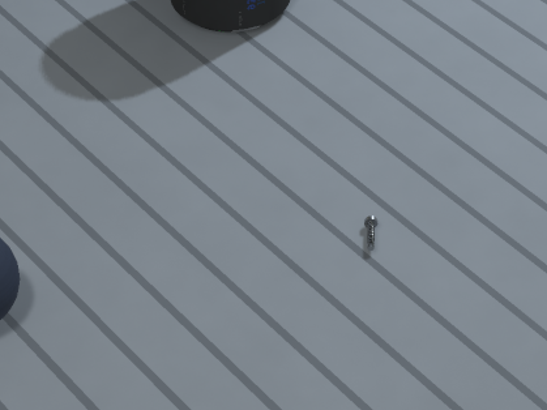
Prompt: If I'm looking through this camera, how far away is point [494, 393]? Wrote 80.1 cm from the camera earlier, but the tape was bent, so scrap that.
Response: 89.6 cm.

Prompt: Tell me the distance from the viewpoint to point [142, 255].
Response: 97.5 cm.

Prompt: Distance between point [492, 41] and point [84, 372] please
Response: 37.5 cm.

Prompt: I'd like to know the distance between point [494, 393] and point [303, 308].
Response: 11.5 cm.

